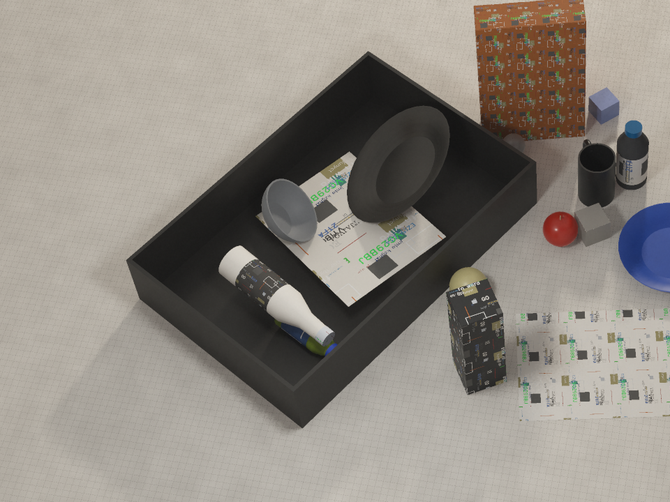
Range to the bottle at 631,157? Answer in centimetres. 319
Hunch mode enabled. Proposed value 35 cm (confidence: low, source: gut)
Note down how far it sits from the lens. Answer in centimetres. 319
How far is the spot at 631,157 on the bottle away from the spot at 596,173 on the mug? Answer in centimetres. 7
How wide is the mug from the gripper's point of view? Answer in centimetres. 6
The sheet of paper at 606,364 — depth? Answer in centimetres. 307
